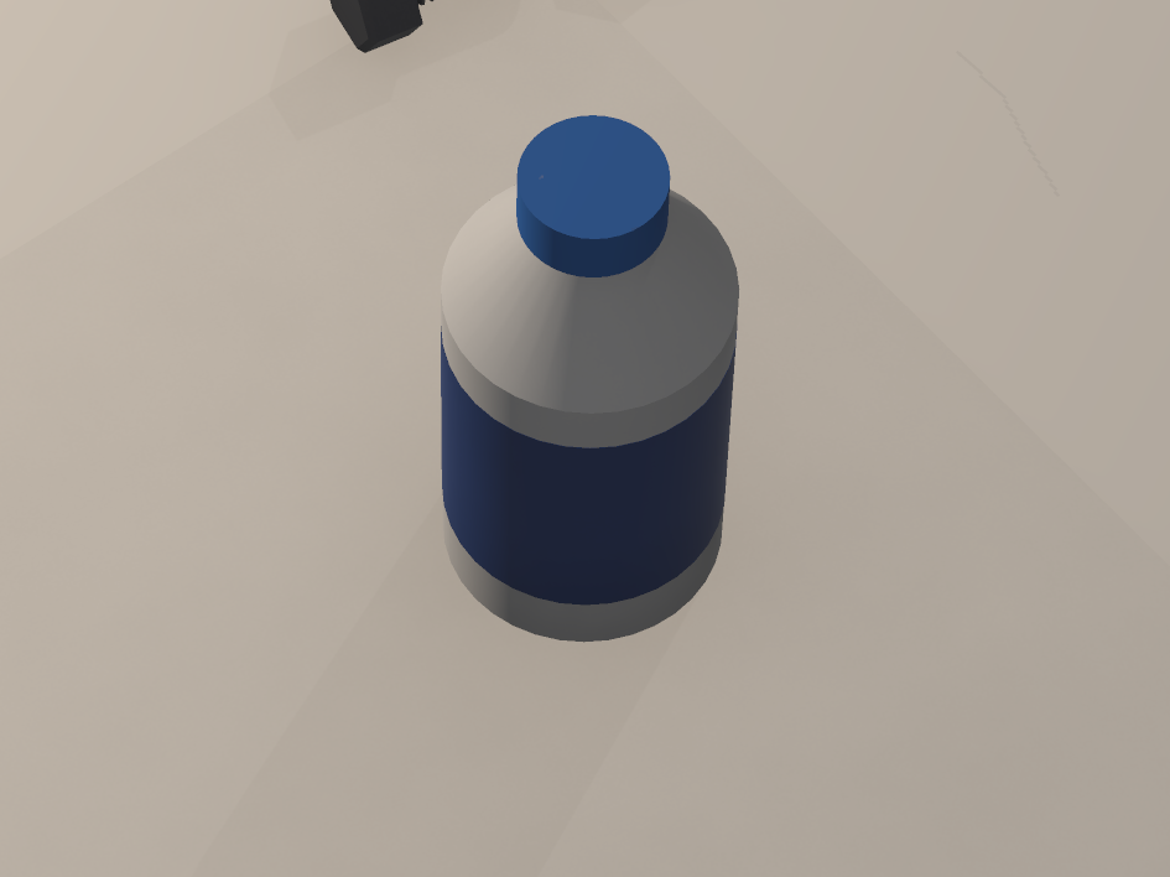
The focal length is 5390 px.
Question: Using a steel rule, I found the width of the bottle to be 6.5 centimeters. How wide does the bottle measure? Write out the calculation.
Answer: Physical span = 6.5 cm (given)
There's nothing to calculate: the width is 6.5 cm.
